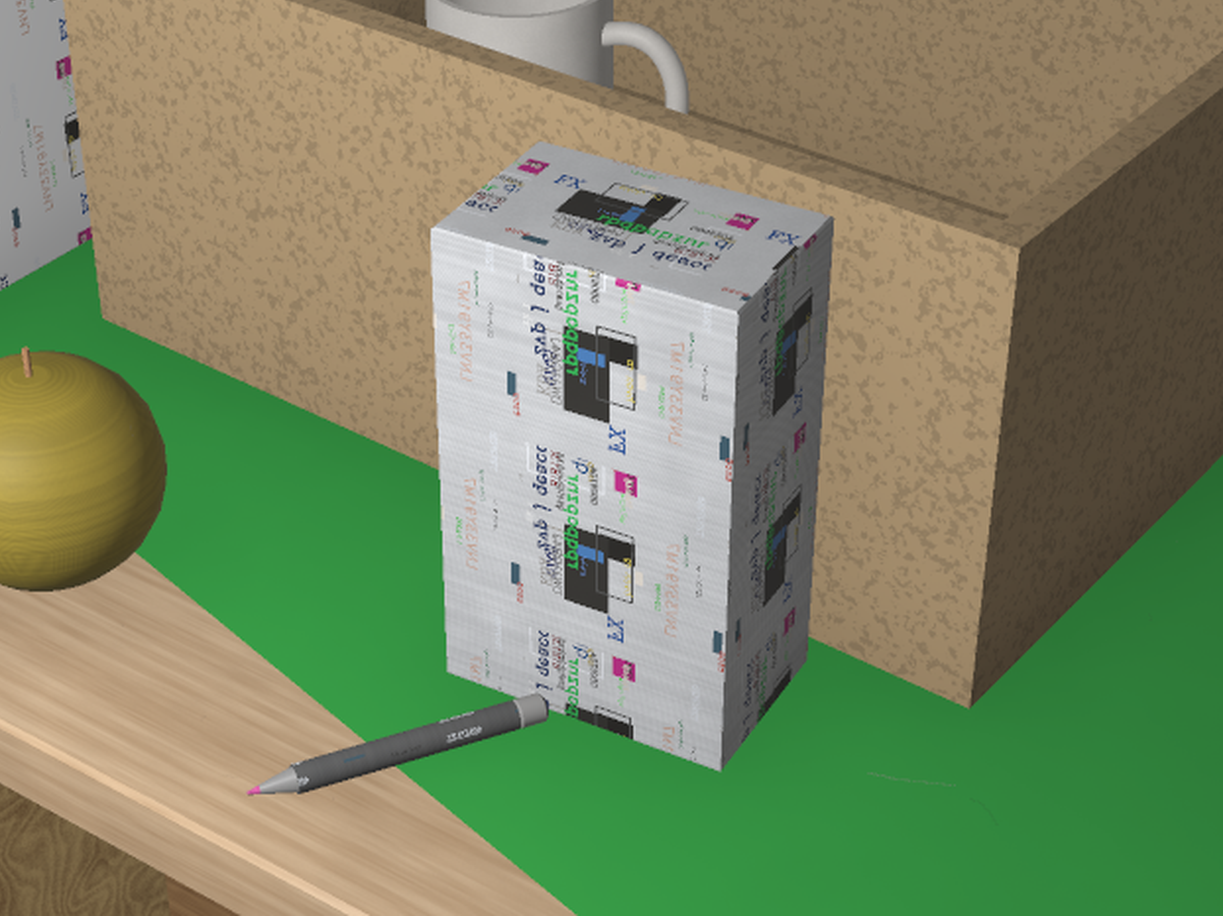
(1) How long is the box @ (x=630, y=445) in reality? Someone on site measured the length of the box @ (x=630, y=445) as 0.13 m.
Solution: 0.13 m
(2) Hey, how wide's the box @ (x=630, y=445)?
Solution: 0.08 m
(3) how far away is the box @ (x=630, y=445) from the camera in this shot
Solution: 0.55 m
